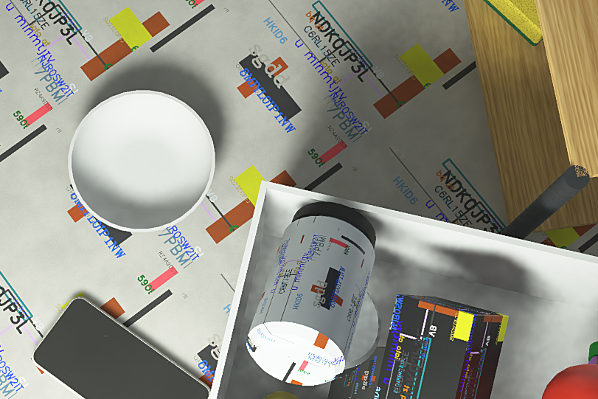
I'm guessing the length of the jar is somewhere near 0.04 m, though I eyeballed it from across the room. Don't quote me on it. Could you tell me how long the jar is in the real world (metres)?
0.14 m
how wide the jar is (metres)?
0.07 m
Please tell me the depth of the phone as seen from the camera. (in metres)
1 m
